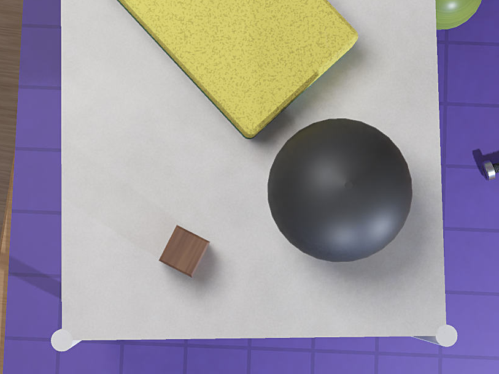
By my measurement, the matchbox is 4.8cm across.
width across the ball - 6cm
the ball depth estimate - 55cm
